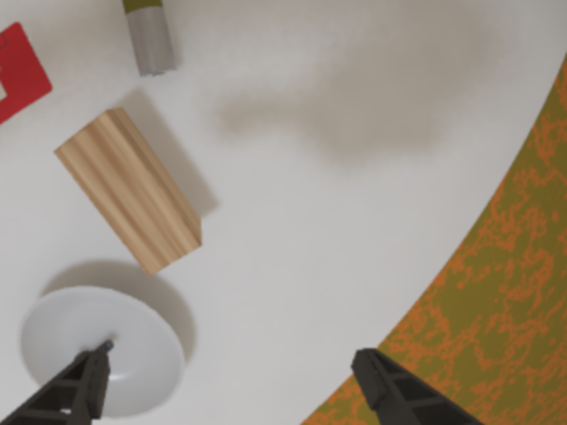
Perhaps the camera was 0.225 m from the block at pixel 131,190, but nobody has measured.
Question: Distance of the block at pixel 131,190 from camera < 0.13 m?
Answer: no

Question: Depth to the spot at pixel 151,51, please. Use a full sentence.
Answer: The depth of the spot at pixel 151,51 is 0.173 m.

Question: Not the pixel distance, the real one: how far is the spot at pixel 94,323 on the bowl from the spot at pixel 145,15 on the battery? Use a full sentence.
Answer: Going straight from the spot at pixel 94,323 on the bowl to the spot at pixel 145,15 on the battery covers 0.205 m.

